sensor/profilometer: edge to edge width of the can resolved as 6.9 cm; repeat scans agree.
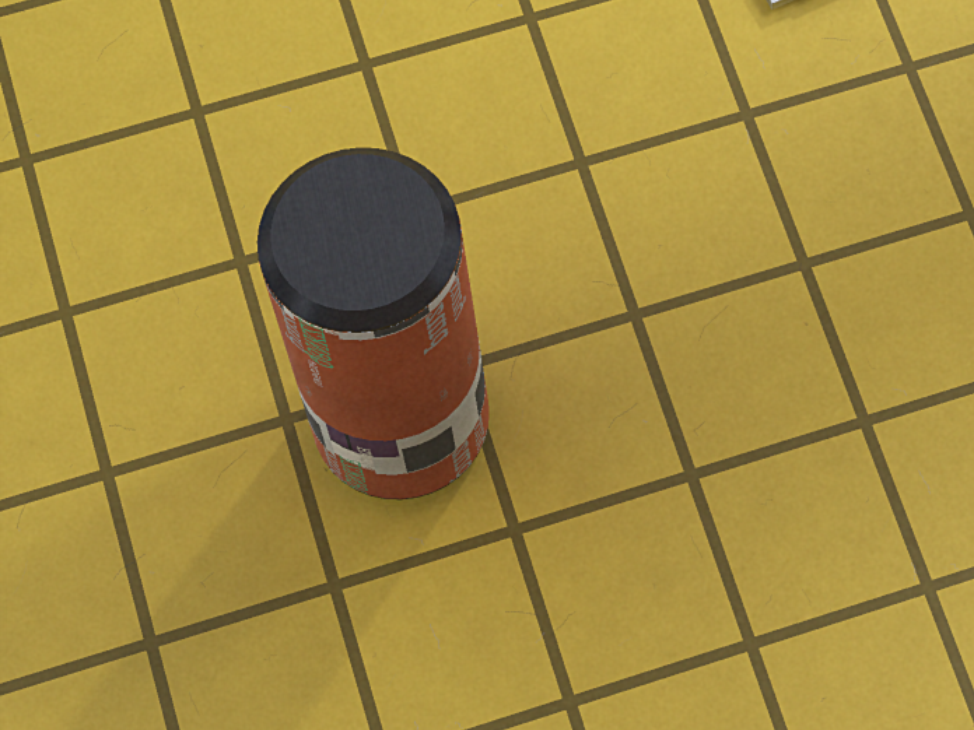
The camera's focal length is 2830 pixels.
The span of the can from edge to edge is 6.9 cm.
